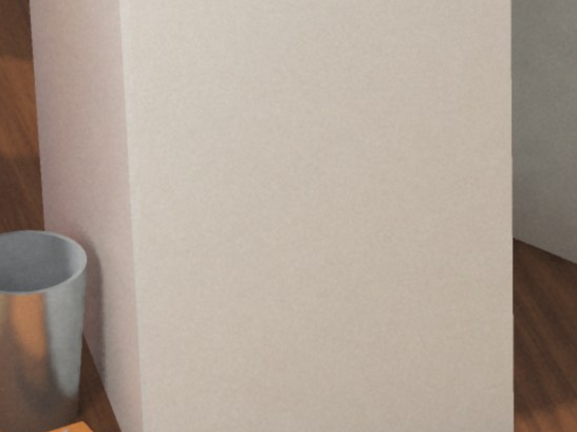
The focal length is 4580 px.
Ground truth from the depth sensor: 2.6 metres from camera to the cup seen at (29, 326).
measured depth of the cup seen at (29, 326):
2.6 metres.
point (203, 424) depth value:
2.6 metres.
